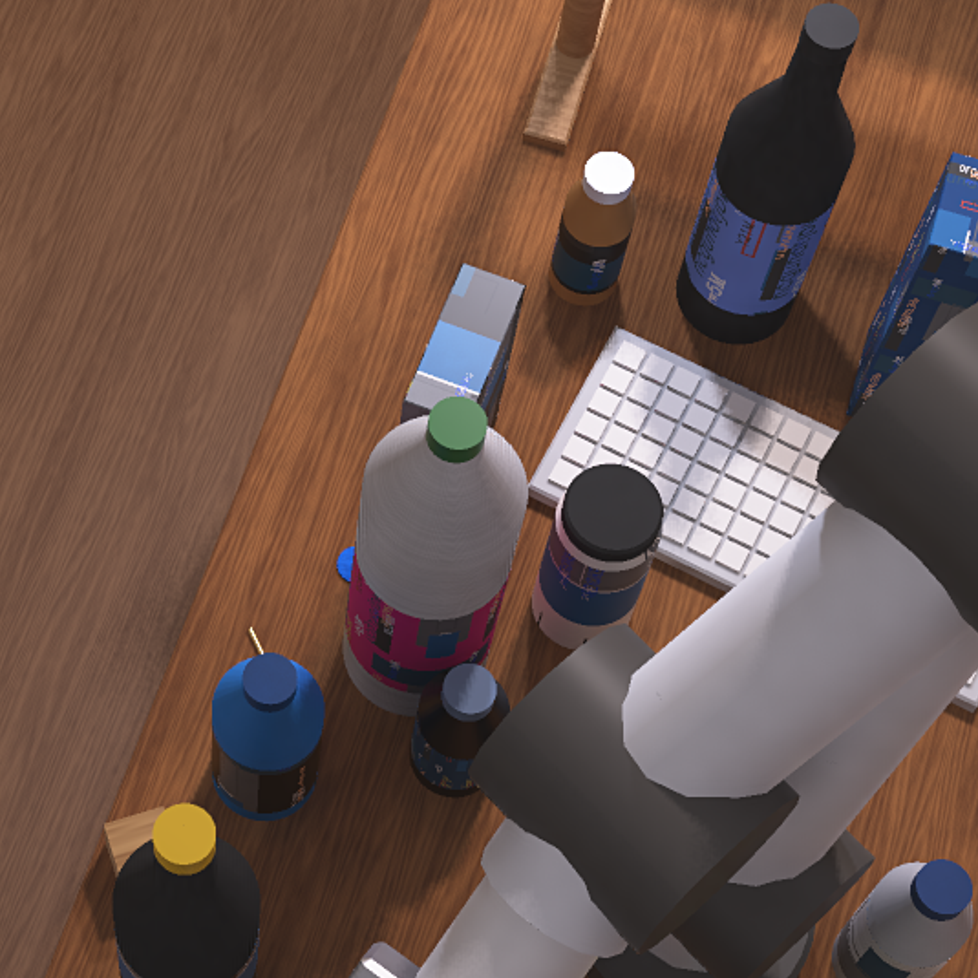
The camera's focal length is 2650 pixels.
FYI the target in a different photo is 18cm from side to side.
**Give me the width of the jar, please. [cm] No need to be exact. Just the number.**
6

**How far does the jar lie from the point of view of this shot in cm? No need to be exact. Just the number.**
149

